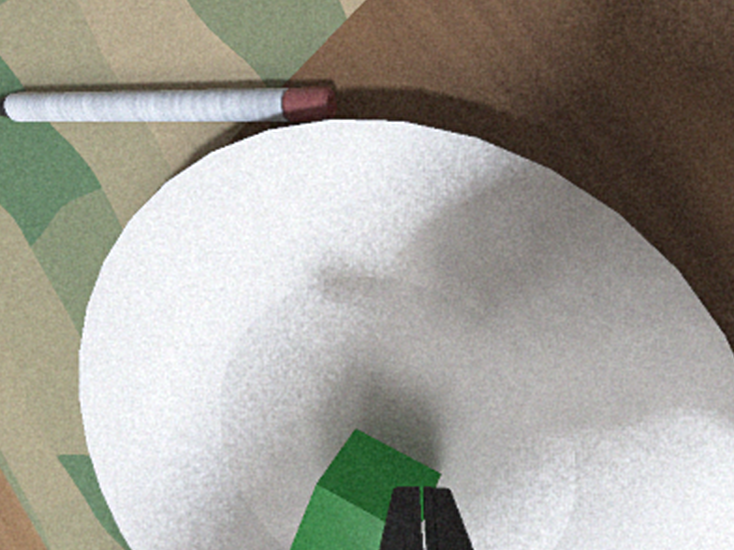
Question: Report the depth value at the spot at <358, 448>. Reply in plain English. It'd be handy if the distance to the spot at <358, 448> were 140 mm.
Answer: 184 mm.

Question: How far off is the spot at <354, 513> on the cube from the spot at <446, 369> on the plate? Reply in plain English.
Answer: They're about 48 mm apart.

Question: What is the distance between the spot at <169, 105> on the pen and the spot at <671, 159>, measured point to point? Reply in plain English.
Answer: 137 mm

